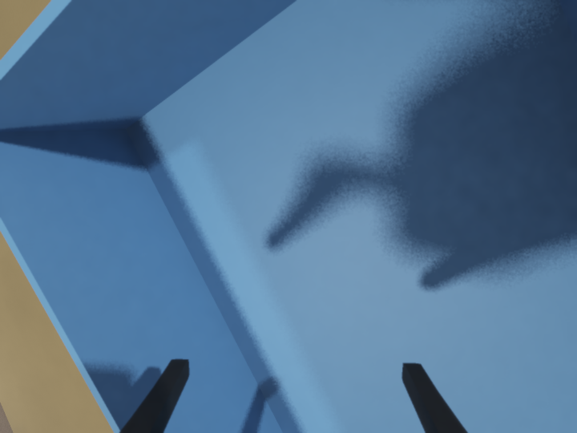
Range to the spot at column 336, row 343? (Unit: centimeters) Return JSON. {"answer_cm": 16}
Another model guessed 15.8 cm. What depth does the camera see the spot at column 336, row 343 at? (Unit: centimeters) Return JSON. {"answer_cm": 16}
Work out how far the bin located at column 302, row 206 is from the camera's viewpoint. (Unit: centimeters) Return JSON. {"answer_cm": 14.8}
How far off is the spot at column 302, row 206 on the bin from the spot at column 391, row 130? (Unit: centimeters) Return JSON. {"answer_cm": 4.7}
